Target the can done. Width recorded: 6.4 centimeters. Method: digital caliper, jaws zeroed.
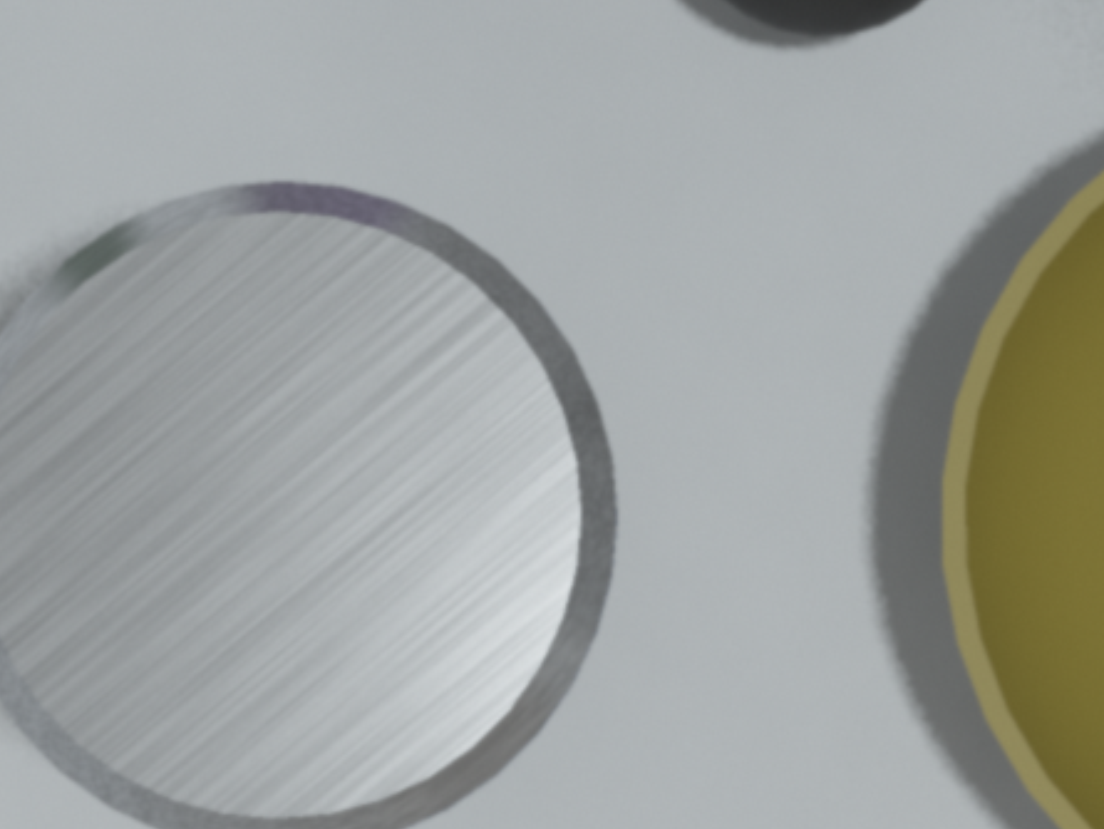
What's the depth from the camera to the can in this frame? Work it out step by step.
Actual size = 6.4 cm (given)
Edge pixels: (44, 753), (517, 280)
Apparent size = sqrt((517 - 44)**2 + (753 - 280)**2) = 669 px
Focal length ~ 3370 px
Depth = focal length * actual size / apparent size = 3370 * 6.4 / 669 = 32.2 cm
